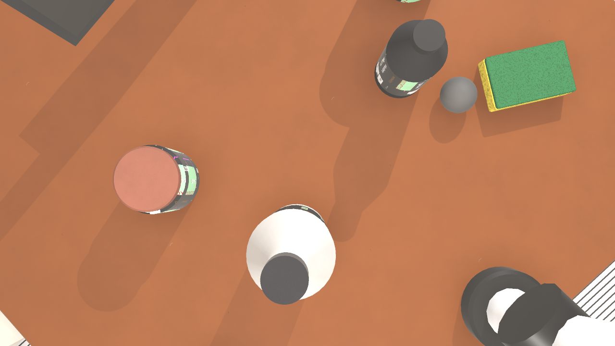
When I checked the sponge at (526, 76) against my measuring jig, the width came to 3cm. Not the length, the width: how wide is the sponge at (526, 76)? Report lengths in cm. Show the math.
Actual size ≈ 3.0 cm (given)
So the width is 3.0 cm.
